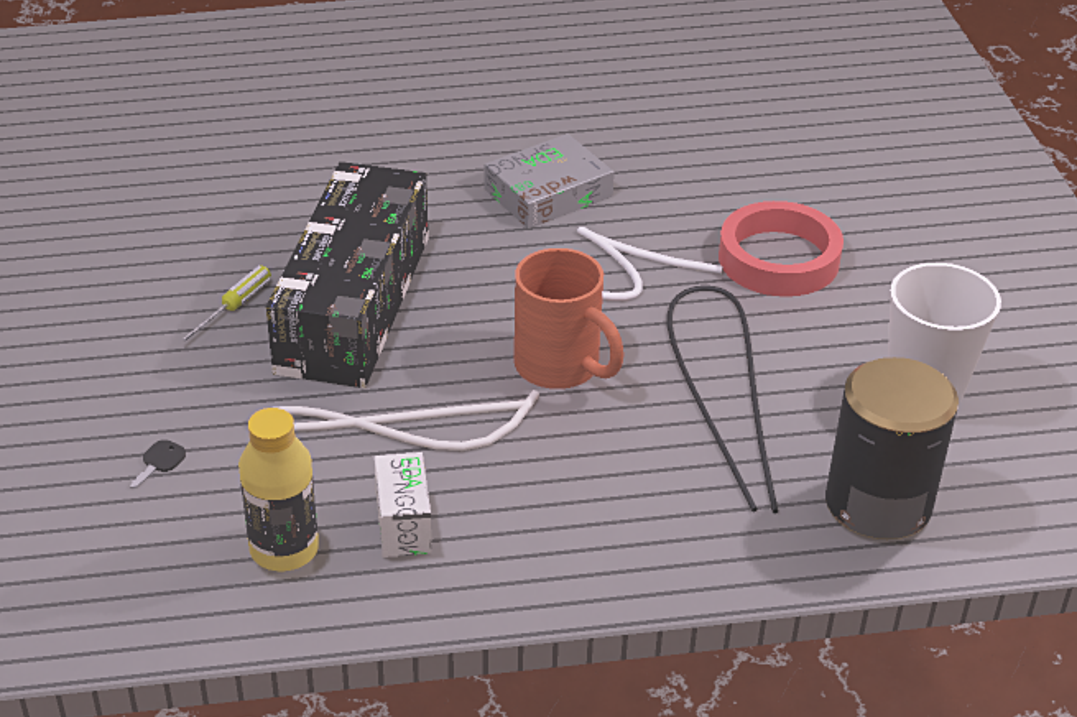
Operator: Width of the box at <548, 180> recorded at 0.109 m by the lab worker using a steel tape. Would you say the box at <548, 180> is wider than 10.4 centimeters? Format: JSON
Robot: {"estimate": true}
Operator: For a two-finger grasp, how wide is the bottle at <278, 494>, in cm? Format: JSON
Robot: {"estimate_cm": 5.4}
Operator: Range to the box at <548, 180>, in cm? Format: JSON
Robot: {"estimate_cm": 174.3}
